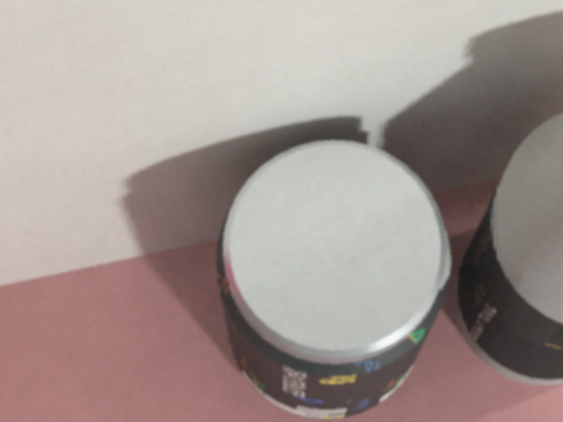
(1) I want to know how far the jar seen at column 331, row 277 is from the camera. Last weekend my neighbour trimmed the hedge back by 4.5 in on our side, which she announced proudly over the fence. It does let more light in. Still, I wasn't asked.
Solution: approximately 19.2 in
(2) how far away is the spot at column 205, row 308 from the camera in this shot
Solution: approximately 24.5 in
